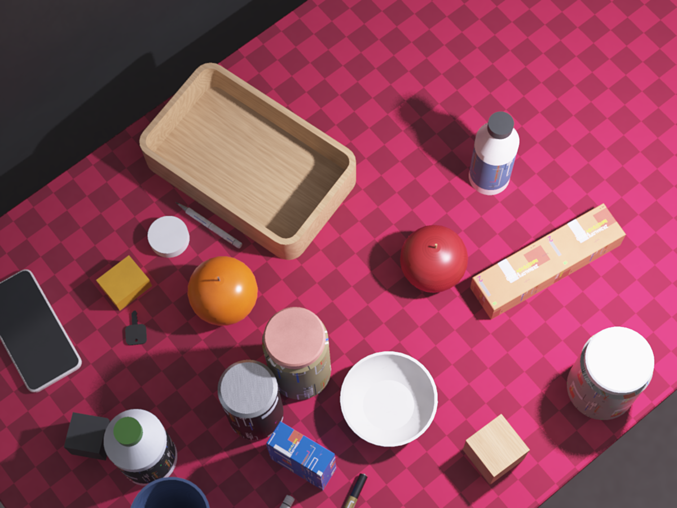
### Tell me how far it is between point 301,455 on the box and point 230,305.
0.2m

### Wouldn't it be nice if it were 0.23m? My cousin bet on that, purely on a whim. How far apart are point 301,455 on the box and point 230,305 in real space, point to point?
0.2m

